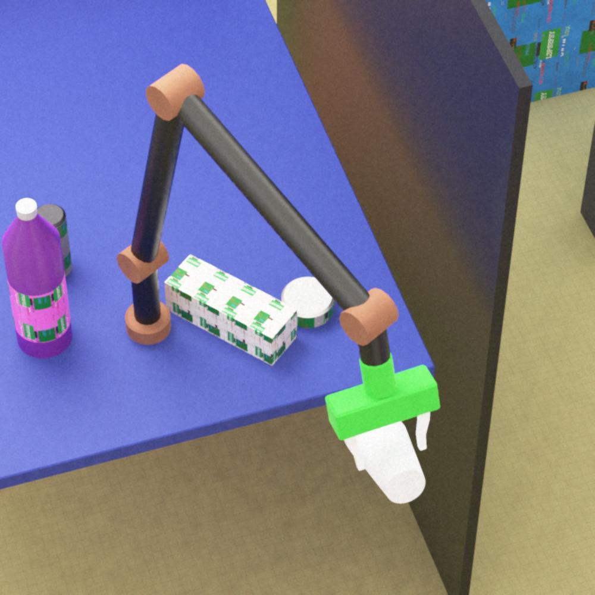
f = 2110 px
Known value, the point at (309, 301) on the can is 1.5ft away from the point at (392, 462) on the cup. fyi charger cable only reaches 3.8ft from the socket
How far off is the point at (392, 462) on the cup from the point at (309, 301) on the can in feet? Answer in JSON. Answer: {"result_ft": 1.5}
